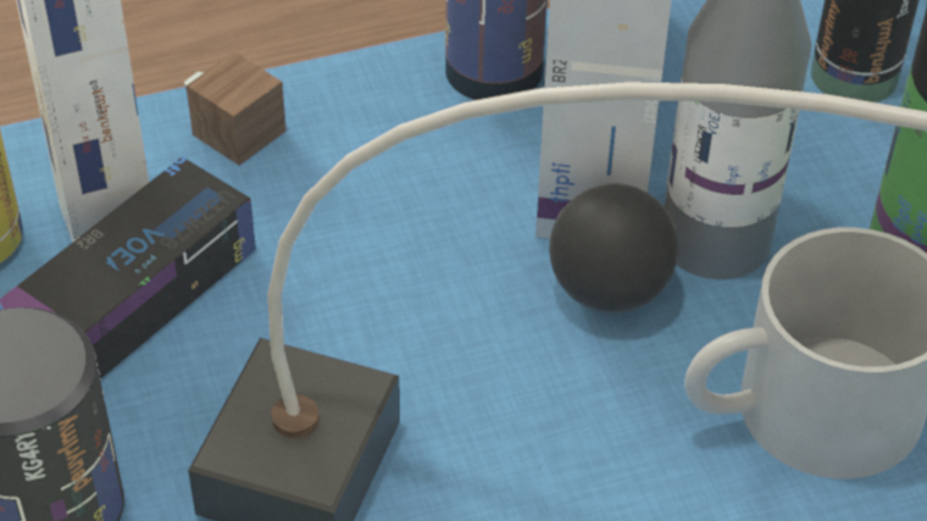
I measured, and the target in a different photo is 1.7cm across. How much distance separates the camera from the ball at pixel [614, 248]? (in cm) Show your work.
Real size: about 6.4 cm
Edge pixels: (568, 293), (659, 203)
Apparent size = sqrt((659 - 568)^2 + (293 - 203)^2) = 128 px
Focal length: about 1920 px
Distance = focal length * real size / apparent size = 1920 * 6.4 / 128 = 96.0 cm
